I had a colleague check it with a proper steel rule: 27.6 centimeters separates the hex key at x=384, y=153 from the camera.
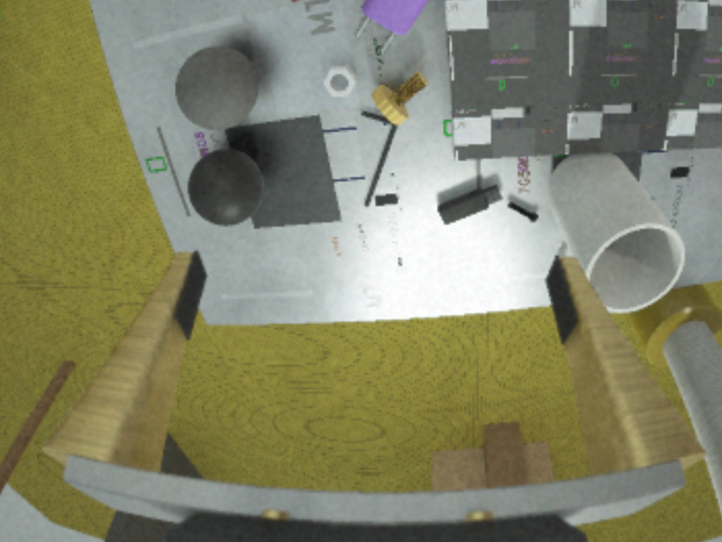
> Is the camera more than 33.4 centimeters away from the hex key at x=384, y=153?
no
